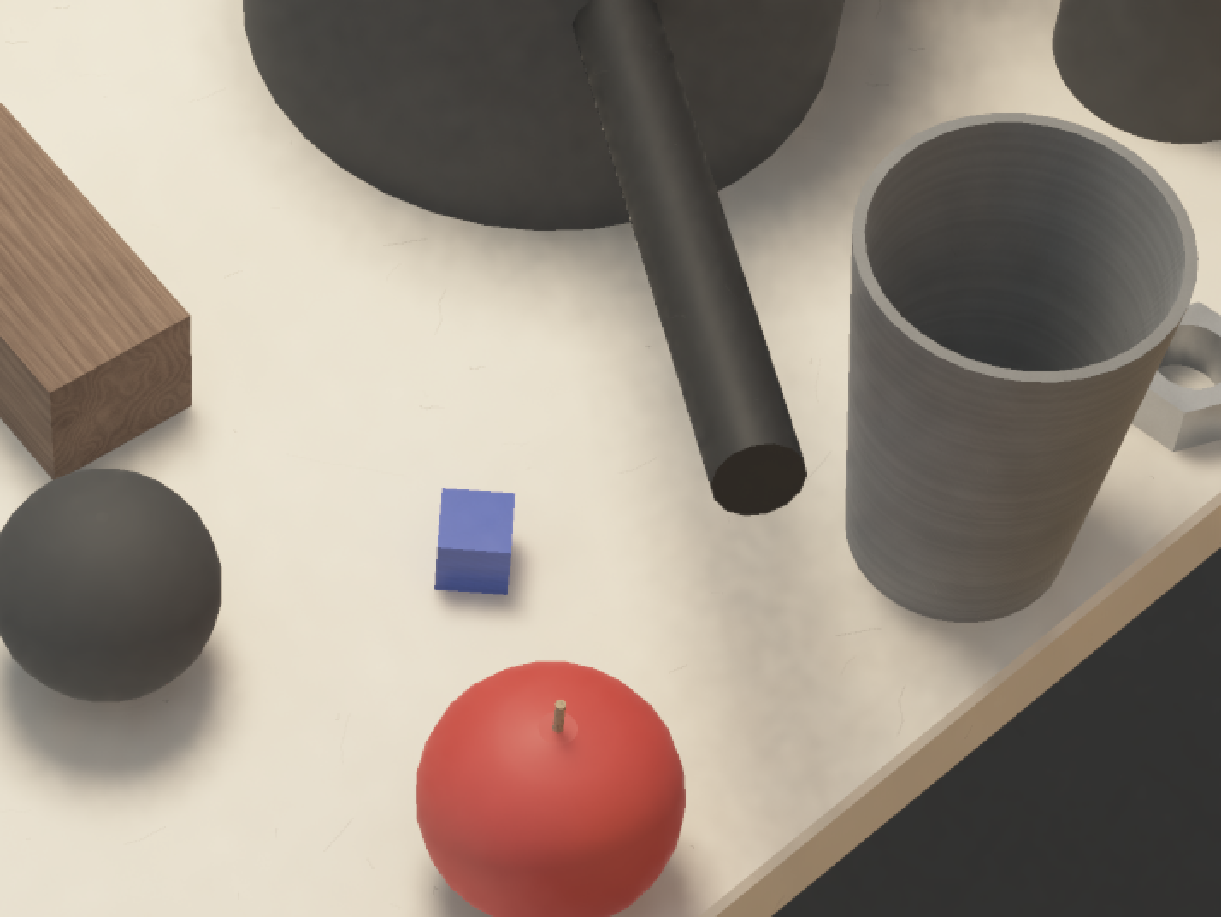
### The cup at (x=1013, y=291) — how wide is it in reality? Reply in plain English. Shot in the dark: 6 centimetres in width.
About 7.3 centimetres.

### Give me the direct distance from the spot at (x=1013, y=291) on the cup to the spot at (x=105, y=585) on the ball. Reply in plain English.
It comes to 23.7 centimetres.

